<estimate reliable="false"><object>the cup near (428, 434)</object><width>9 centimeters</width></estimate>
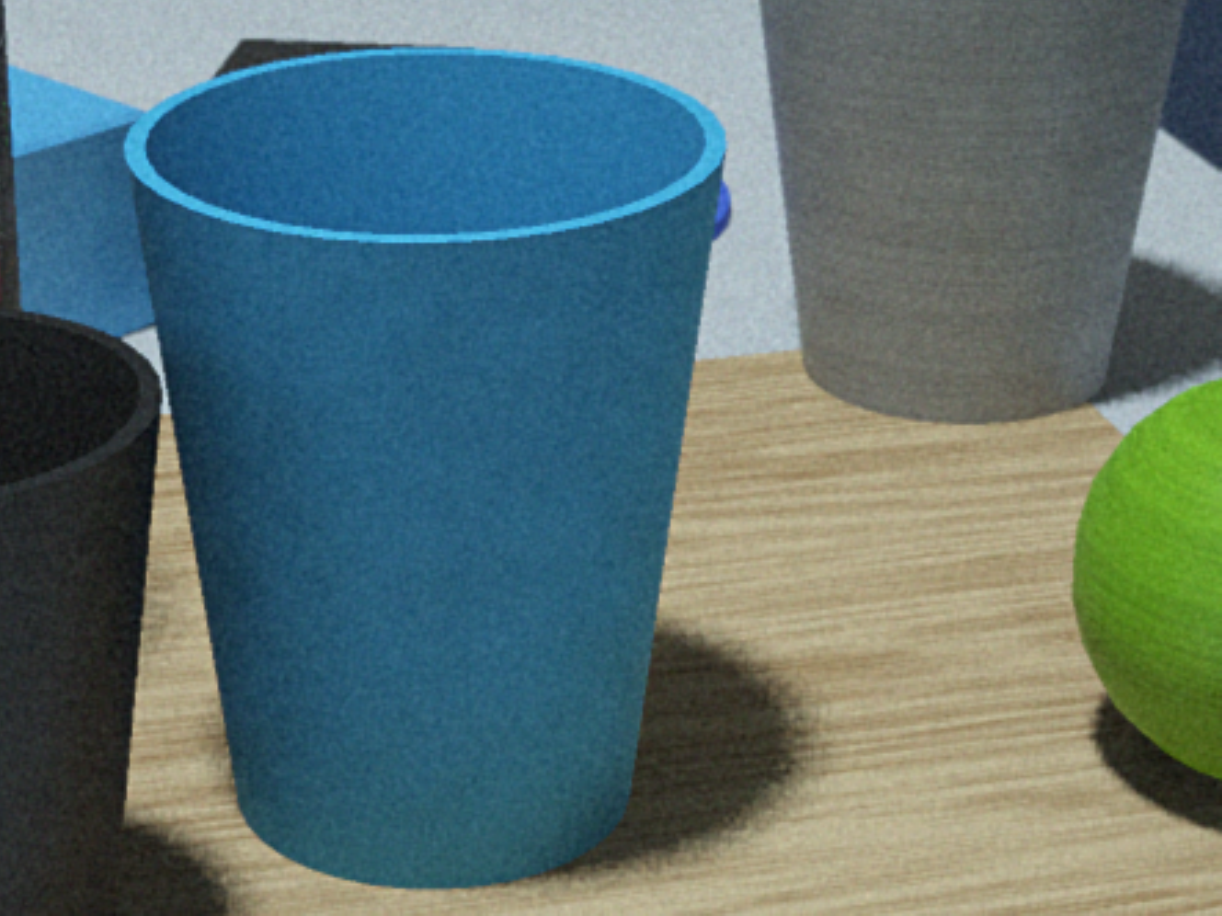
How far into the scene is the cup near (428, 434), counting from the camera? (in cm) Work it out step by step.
True span ≈ 7.4 cm
Endpoints: (180, 467), (677, 467)
Span in pixels = 677 − 180 = 497 px
Focal length ≈ 3590 px
Depth = focal length × true span / span in pixels = 3590 × 7.4 / 497 = 53.5 cm
